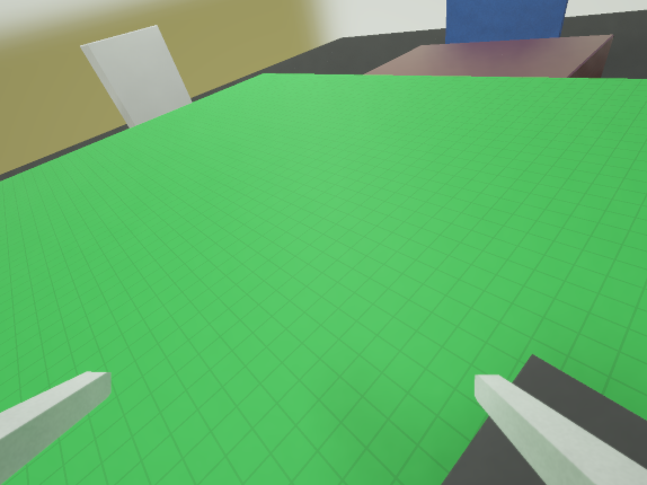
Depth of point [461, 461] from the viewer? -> About 12.3 cm.
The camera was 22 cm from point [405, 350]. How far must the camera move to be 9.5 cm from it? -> 12.5 cm.
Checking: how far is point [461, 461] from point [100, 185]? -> About 69 cm.
